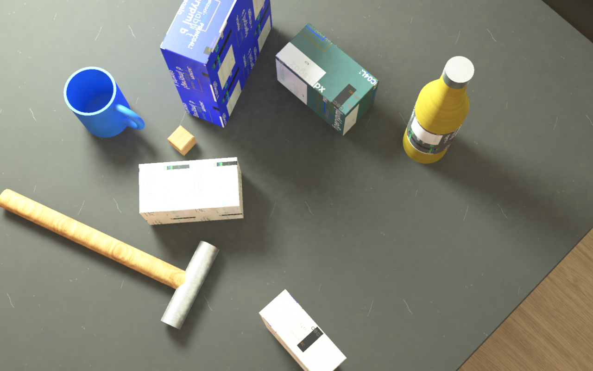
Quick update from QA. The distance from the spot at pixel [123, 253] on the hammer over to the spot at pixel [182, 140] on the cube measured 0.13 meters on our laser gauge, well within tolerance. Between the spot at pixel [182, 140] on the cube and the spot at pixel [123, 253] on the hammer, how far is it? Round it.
0.13 meters
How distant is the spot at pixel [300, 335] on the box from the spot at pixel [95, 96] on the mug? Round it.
0.37 meters
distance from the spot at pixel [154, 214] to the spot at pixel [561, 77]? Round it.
0.46 meters
